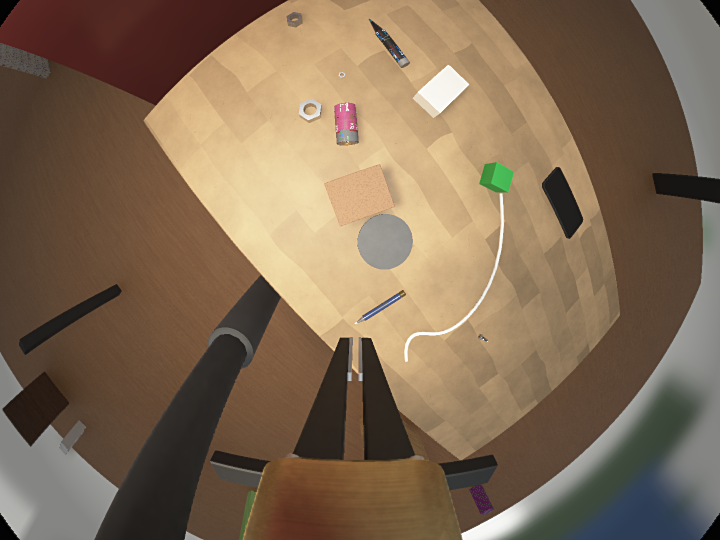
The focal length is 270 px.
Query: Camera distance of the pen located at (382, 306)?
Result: I'd estimate 45.1cm.
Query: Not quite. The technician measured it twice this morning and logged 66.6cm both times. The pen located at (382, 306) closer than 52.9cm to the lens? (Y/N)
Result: N.
